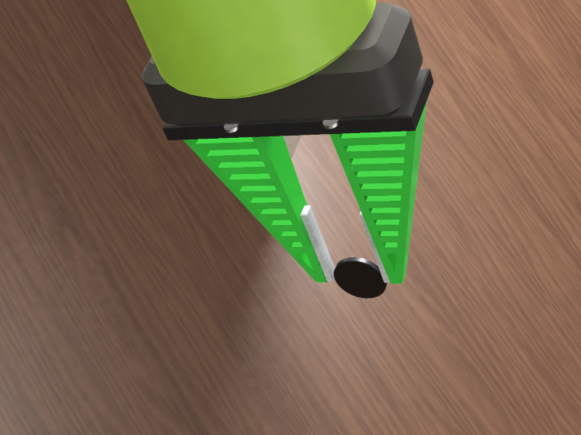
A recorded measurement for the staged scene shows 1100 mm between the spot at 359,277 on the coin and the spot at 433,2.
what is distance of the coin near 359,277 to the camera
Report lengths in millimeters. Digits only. 381
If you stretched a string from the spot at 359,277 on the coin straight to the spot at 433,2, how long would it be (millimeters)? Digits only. 1100
